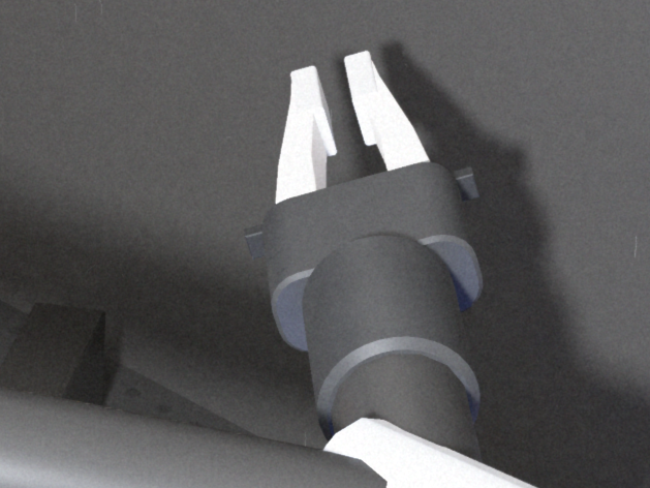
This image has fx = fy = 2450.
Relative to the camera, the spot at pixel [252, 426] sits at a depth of 120.6 centimetres.
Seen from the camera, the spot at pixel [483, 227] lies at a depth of 106.6 centimetres.
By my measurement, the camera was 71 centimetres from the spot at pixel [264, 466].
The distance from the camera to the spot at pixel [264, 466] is 71 centimetres.
